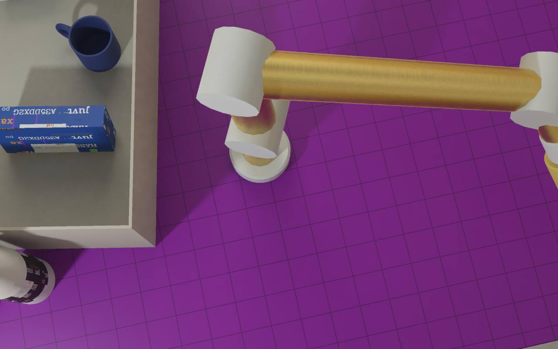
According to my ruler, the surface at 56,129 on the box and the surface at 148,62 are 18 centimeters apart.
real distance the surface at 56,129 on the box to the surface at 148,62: 18 centimeters
